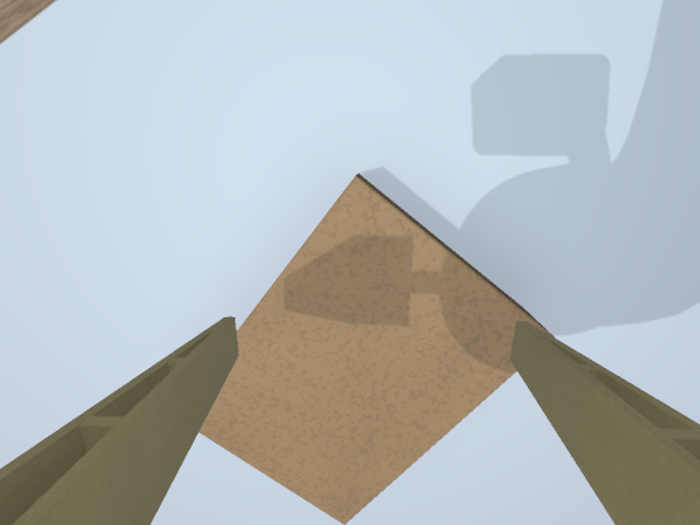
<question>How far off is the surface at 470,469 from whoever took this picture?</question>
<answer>20.6 centimeters.</answer>
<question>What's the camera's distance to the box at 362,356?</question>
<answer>15.1 centimeters.</answer>
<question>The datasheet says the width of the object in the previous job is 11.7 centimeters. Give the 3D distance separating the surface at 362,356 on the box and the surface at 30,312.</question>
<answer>19.3 centimeters.</answer>
